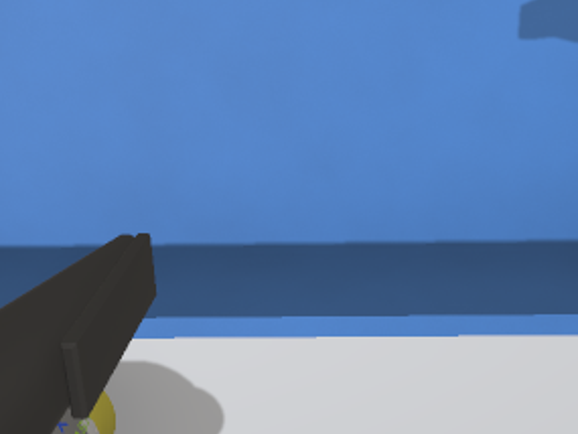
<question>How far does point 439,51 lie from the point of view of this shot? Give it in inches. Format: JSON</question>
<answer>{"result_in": 9.2}</answer>
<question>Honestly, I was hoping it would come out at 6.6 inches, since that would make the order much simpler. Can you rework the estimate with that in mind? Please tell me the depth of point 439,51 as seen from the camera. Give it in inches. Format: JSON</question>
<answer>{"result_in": 9.2}</answer>
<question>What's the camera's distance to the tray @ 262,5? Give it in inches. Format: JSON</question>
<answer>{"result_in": 9.3}</answer>
